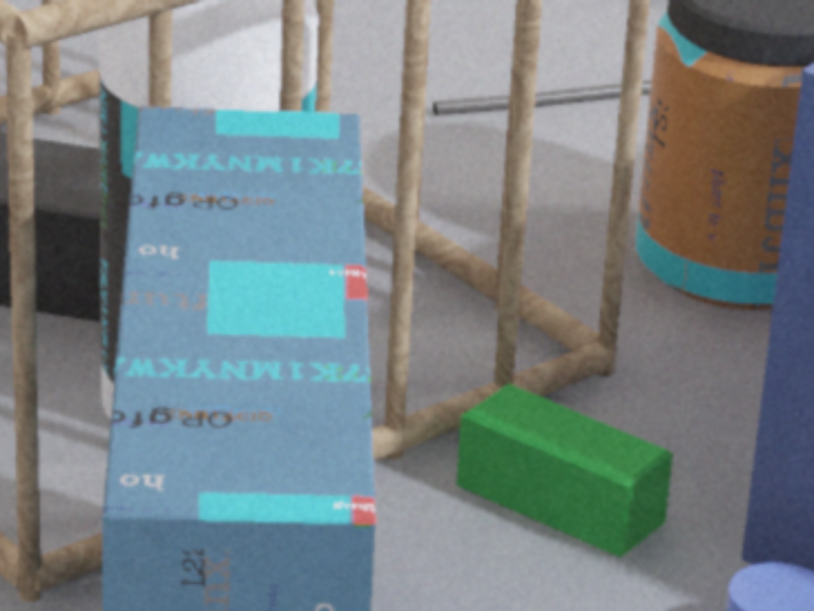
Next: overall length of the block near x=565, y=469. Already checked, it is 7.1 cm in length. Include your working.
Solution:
True size ≈ 7.1 cm (given)
There's nothing to calculate: the length is 7.1 cm.
